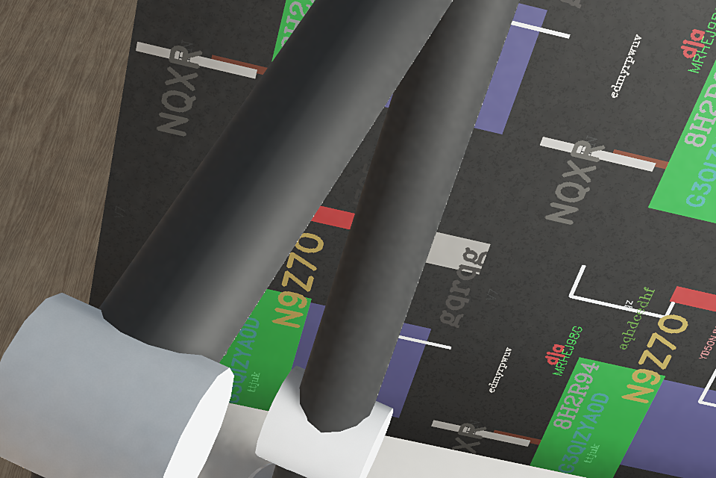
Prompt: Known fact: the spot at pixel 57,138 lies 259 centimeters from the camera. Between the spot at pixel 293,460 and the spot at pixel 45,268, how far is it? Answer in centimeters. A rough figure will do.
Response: ~149 centimeters

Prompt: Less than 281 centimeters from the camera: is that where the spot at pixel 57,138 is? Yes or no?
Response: Yes

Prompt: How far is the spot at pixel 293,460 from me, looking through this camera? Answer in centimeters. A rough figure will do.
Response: ~90 centimeters

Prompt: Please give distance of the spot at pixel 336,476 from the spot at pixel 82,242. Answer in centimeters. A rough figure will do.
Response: ~156 centimeters

